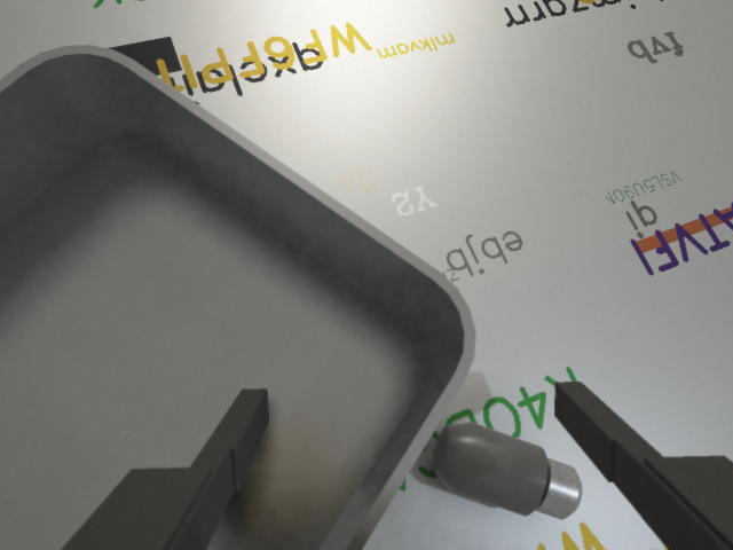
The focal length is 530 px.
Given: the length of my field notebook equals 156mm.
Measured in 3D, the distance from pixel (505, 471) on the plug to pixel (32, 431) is 140mm.
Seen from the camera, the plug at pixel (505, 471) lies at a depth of 153mm.
